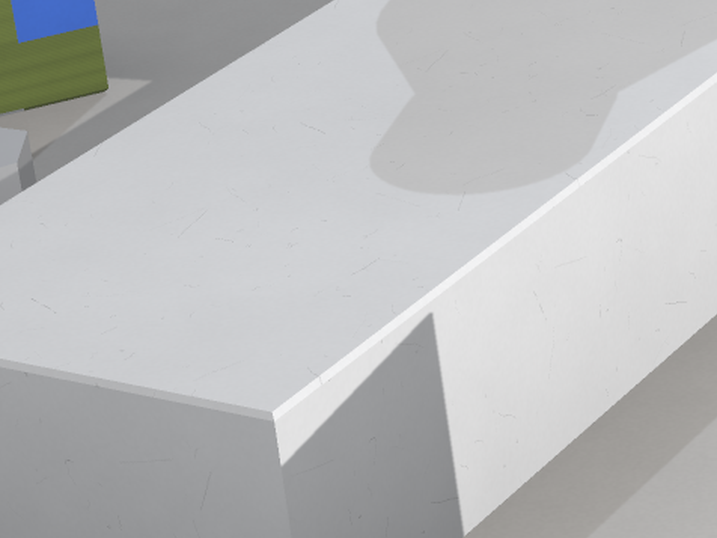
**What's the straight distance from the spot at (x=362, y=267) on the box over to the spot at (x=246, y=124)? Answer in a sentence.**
My estimate is 6.2 cm.

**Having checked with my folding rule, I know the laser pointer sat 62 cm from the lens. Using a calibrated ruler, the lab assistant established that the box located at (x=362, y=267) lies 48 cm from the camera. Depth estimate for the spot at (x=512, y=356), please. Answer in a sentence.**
That's 49 cm.

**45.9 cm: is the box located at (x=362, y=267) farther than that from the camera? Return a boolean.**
True

